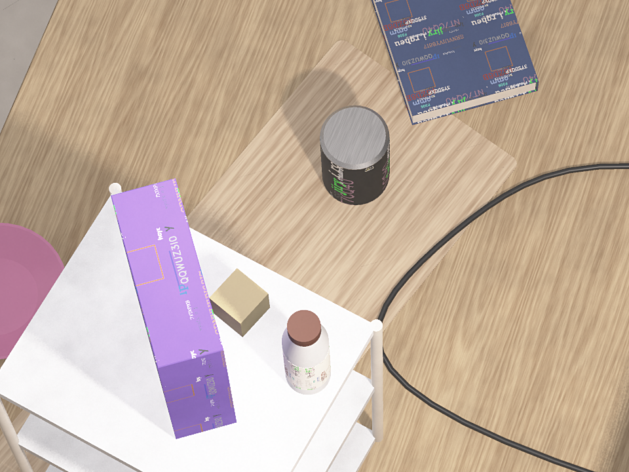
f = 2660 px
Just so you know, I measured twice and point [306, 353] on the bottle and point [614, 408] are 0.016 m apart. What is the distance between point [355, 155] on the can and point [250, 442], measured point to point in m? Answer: ~0.47 m
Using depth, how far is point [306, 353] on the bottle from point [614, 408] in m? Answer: About 0.57 m, going by the photo. Is 0.016 m a typo?
